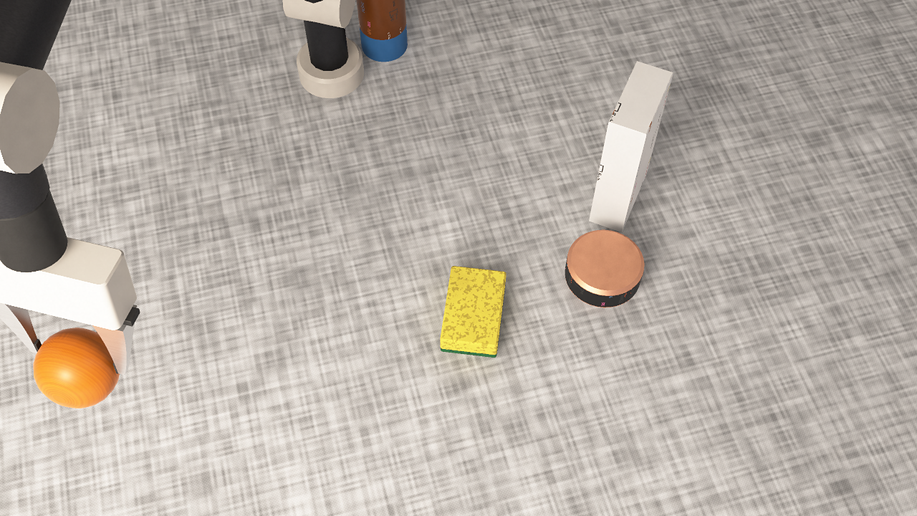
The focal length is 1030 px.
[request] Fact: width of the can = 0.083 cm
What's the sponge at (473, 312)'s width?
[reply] About 0.06 m.
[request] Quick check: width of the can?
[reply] I think there's been a mix-up: it looks like 0.083 m, not 0.083 cm.
